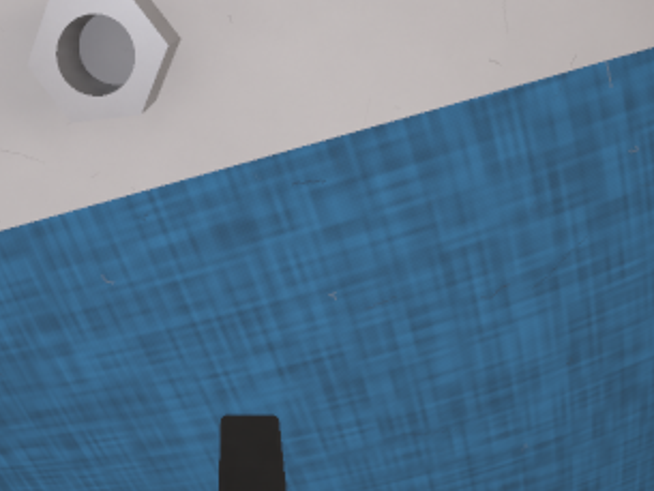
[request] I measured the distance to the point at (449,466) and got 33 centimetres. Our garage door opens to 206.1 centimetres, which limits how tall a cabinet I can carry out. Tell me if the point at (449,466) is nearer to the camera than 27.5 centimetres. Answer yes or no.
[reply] no
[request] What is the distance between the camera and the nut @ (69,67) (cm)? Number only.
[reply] 21.7
